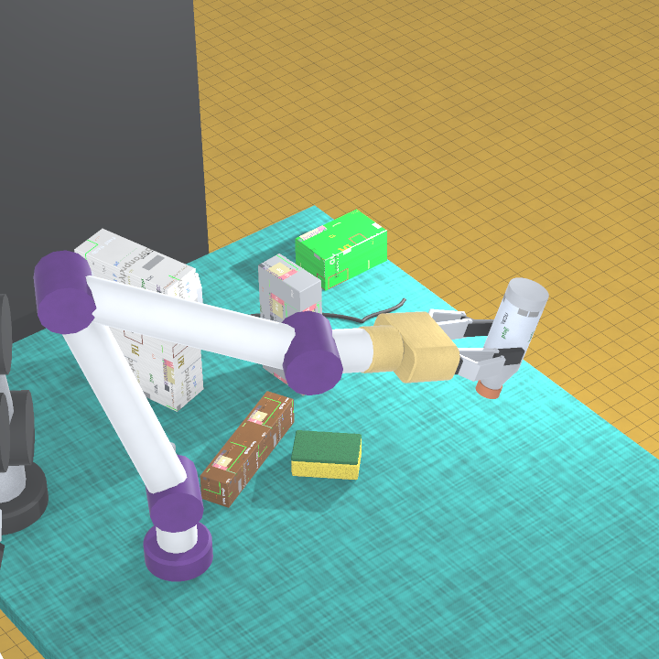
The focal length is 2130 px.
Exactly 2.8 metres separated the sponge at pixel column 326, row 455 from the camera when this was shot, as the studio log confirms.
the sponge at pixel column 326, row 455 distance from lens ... 2.8 metres
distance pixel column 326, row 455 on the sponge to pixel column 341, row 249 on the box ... 0.4 metres
